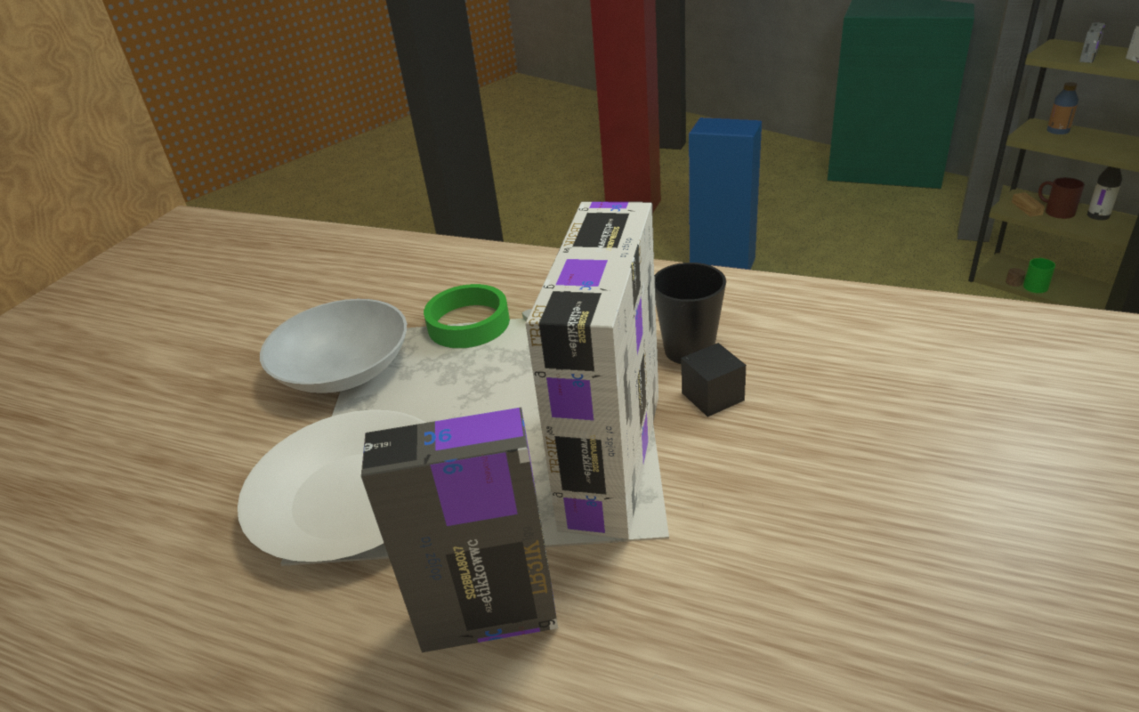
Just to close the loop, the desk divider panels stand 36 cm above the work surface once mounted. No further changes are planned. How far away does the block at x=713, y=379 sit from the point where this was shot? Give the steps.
Actual size ~ 6.6 cm
Edges: (682, 392), (745, 365)
Size in pixels = sqrt((745 - 682)**2 + (392 - 365)**2) = 69 px
Focal length ~ 810 px
Distance from the camera = focal length * actual size / size in pixels = 810 * 6.6 / 69 = 77.5 cm
